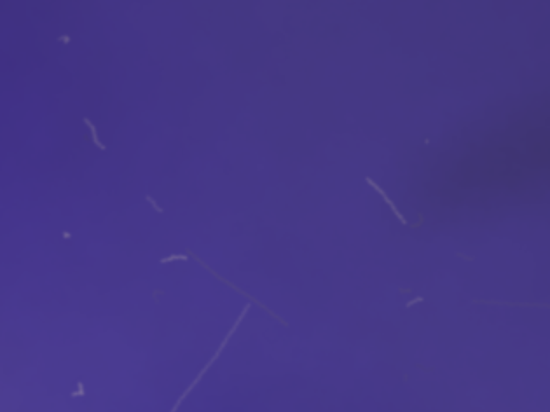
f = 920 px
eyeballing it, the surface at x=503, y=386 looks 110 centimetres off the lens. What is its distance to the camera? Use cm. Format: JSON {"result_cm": 18.3}
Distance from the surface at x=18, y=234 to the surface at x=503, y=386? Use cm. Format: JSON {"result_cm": 10.3}
